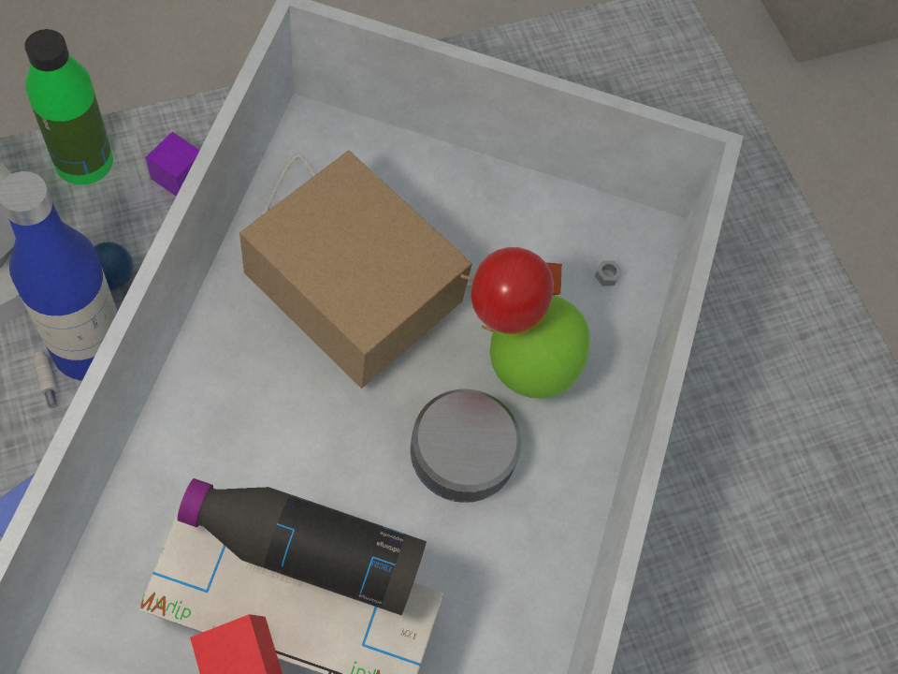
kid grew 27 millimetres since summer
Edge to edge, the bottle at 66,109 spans 50 millimetres.
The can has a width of 84 millimetres.
